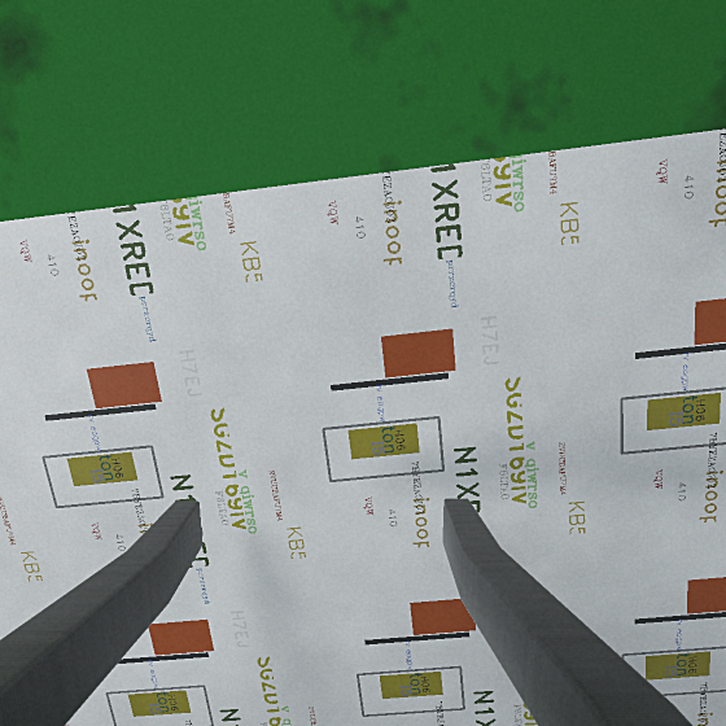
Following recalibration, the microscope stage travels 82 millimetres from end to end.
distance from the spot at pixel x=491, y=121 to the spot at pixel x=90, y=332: 134 millimetres
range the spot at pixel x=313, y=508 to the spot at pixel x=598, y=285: 113 millimetres
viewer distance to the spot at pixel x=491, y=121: 127 millimetres
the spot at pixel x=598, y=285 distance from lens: 135 millimetres
